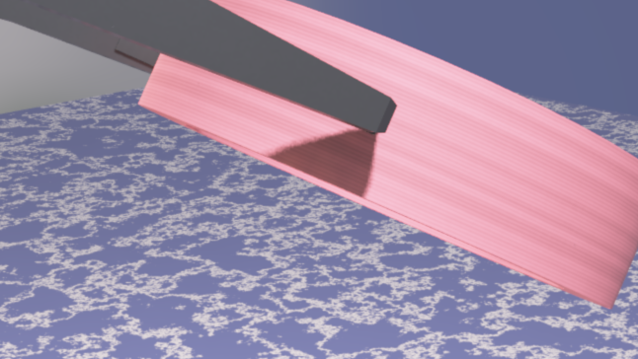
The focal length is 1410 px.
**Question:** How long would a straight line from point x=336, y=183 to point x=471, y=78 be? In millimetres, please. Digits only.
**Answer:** 26

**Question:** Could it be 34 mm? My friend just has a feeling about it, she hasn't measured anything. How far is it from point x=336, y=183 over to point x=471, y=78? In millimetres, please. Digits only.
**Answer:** 26

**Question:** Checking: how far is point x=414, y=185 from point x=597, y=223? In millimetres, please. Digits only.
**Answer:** 34

